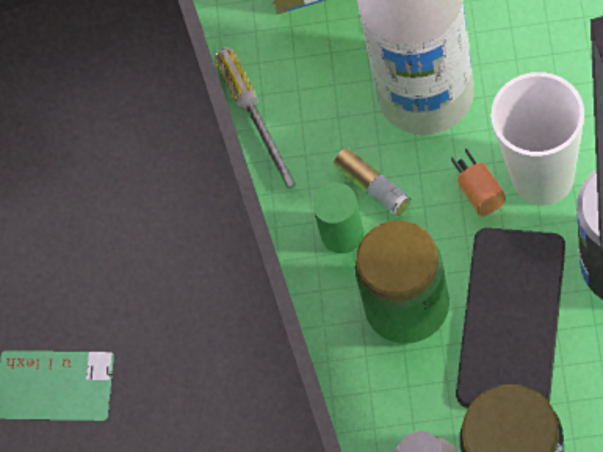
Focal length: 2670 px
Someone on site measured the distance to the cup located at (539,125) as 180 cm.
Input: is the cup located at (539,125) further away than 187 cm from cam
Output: No
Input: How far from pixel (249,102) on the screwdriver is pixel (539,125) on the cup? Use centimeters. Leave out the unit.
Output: 21
